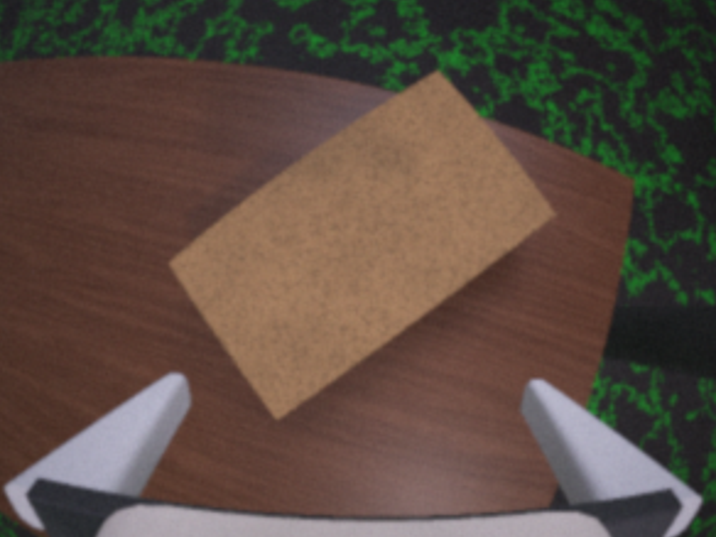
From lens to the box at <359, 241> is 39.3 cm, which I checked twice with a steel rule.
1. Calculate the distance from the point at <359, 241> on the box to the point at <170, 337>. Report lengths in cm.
roughly 27.6 cm
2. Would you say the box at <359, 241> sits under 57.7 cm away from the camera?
yes
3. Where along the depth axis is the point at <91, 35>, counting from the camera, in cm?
roughly 198.4 cm
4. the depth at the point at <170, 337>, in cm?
roughly 49.5 cm
